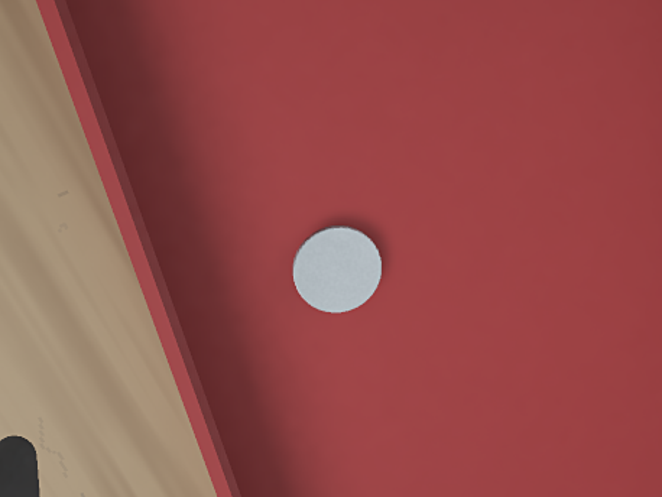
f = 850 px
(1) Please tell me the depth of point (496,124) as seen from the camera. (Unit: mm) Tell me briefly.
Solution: Somewhere near 181 millimetres.
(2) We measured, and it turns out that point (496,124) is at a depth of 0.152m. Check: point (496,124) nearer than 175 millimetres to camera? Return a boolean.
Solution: true
